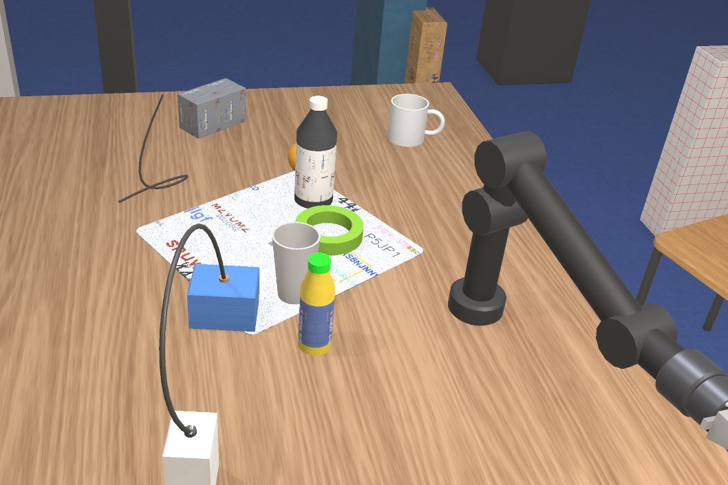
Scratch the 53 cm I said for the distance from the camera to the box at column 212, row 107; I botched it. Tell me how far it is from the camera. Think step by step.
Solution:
Physical size ≈ 9.6 cm
Endpoints: (205, 84), (220, 130)
Size in pixels = √((220 - 205)² + (130 - 84)²) = 48 px
Focal length ≈ 810 px
Depth = focal length · physical size / size in pixels = 810 · 9.6 / 48 = 162.0 cm
